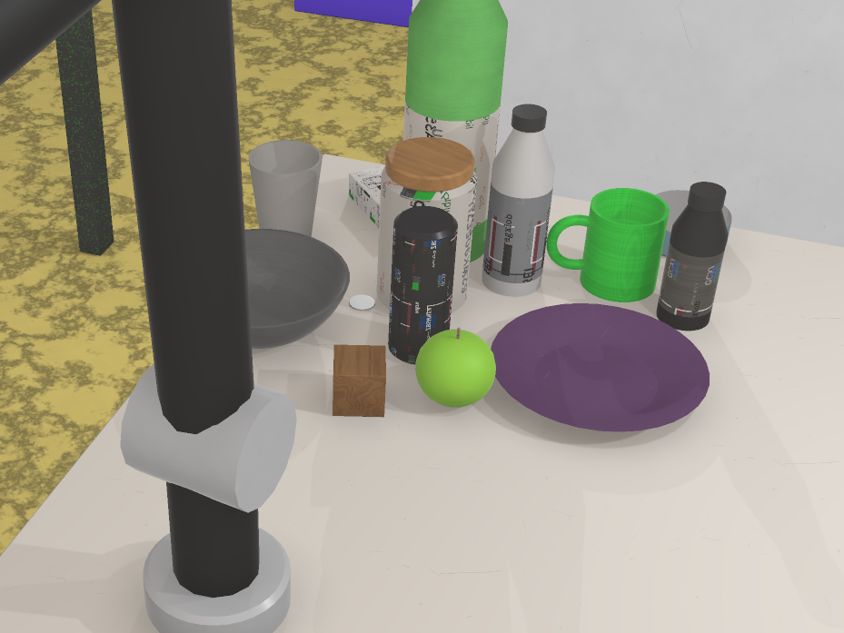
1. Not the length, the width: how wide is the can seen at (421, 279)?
52 mm
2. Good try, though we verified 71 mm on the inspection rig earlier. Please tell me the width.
71 mm
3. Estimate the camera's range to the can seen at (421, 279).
1546 mm
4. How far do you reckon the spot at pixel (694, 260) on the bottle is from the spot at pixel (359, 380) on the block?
441 mm
